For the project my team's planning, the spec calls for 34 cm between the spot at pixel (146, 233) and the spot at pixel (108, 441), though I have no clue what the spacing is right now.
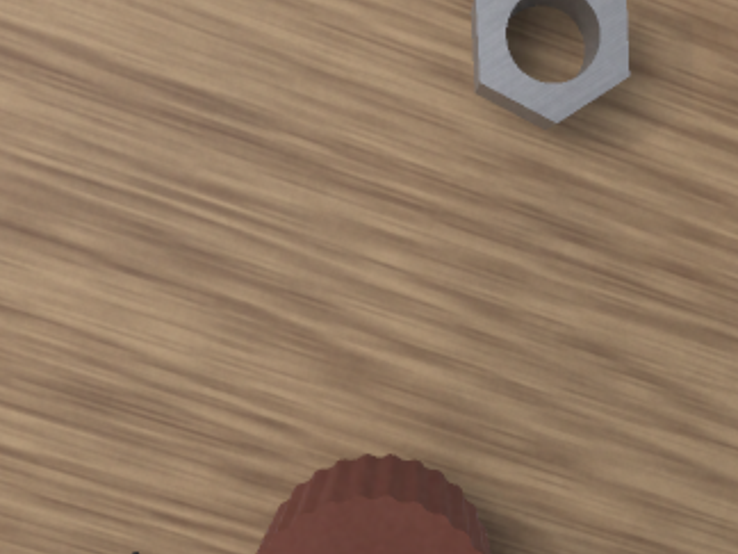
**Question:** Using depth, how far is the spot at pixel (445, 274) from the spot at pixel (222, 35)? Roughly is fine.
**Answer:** 7 cm

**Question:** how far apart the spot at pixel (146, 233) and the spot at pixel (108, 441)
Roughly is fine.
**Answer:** 5 cm

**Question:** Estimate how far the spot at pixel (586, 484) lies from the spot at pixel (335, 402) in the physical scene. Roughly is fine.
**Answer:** 6 cm

